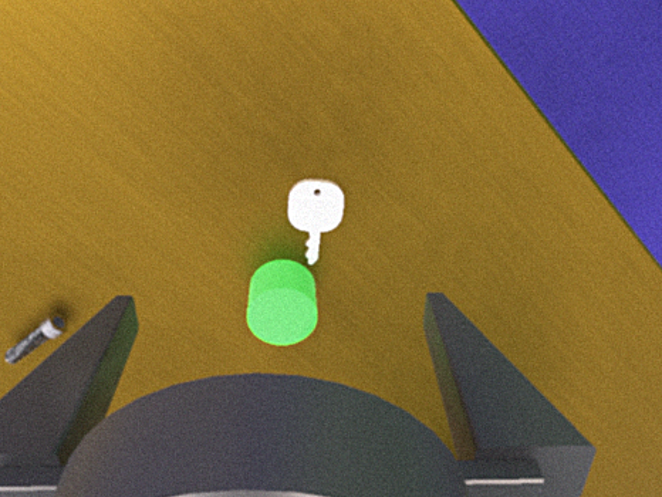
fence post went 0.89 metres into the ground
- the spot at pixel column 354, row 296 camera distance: 0.31 metres
